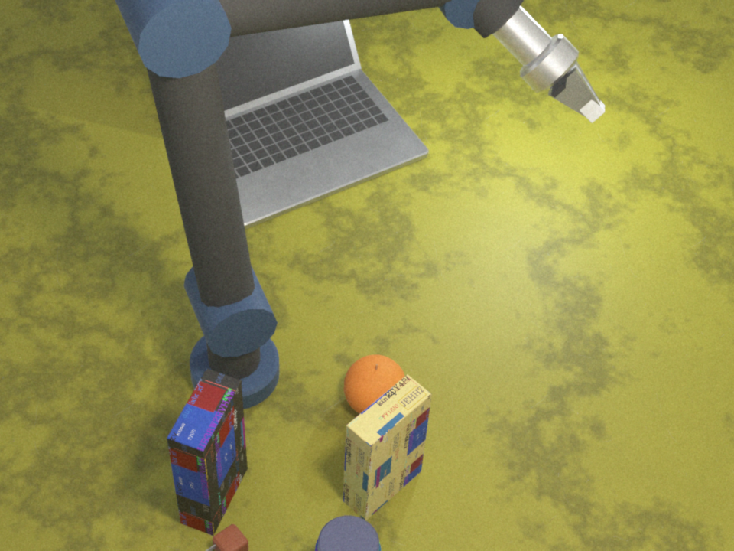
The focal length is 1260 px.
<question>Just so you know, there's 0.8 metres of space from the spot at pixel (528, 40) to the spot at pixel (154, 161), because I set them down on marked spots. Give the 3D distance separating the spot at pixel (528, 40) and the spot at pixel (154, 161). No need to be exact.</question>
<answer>0.8 metres</answer>
